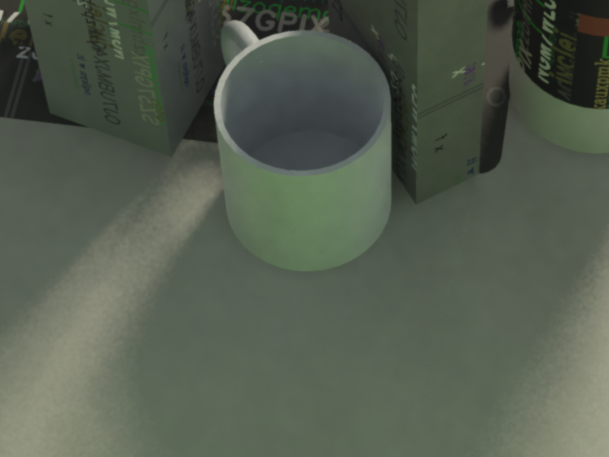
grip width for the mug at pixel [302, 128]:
0.08 m
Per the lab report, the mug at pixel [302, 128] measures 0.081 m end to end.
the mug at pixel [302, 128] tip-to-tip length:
0.081 m
